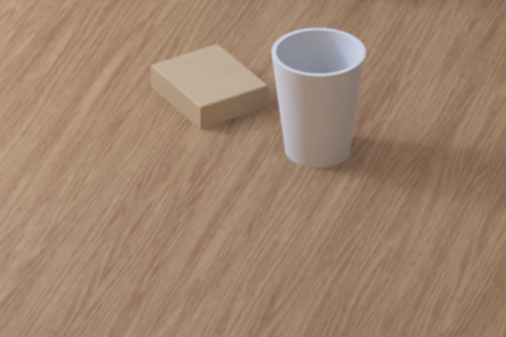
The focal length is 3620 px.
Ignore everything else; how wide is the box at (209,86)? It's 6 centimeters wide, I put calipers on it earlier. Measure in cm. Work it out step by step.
Real span = 6.0 cm (from the question)
Answer: 6.0 cm
